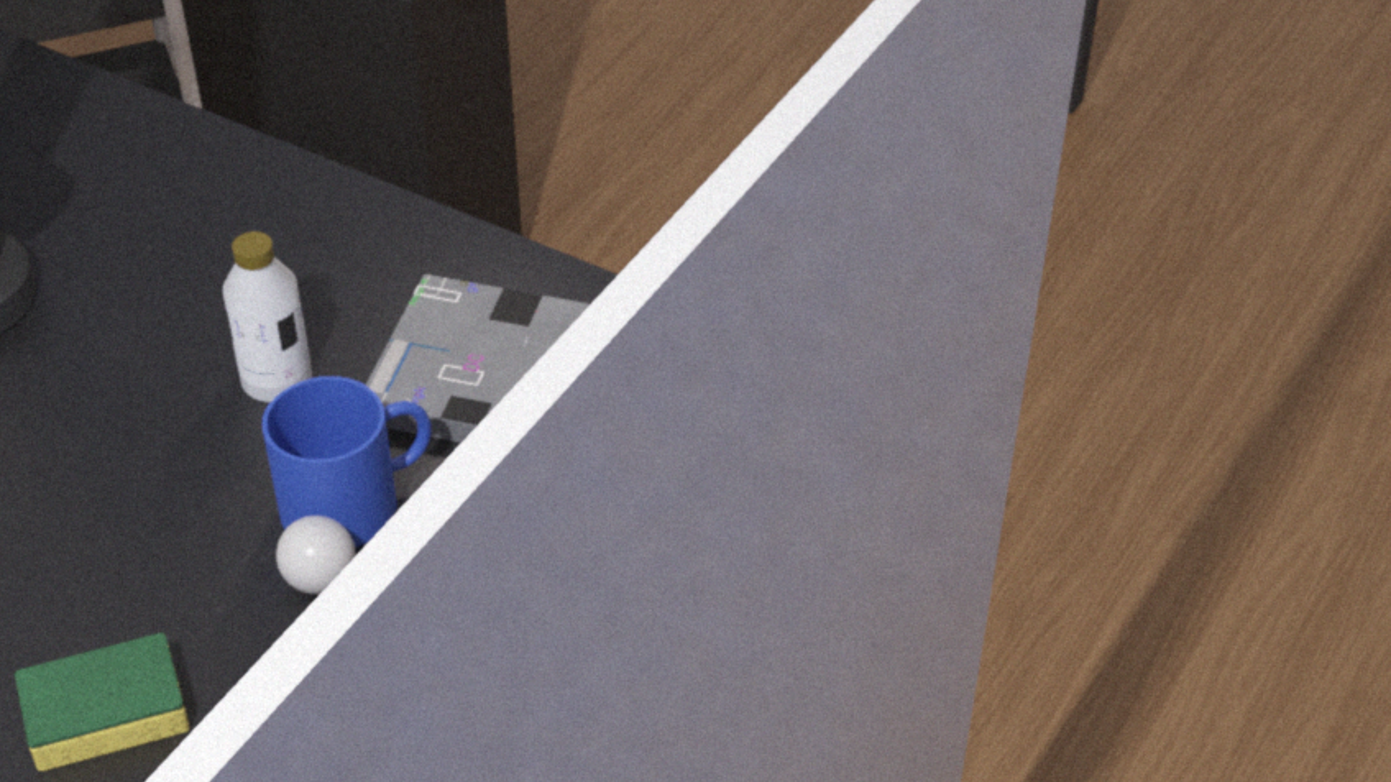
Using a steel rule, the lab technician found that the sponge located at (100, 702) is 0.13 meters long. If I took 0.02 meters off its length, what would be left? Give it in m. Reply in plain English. That would be 0.11 meters.
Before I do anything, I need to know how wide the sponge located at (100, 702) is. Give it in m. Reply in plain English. The sponge located at (100, 702) has a width of 0.09 meters.
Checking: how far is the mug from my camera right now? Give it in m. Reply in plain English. Along the camera's viewing axis, the mug is 2.06 meters out.
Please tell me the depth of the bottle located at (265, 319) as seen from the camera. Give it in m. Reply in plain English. The camera sees the bottle located at (265, 319) at a depth of 2.08 meters.
